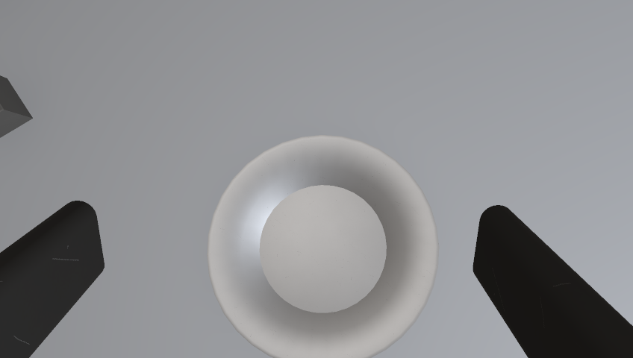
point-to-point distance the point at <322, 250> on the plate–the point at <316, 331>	67 mm
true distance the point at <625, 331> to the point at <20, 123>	421 mm
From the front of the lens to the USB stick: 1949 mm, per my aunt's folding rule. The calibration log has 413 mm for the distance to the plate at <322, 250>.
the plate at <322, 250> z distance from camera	413 mm
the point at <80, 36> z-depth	410 mm
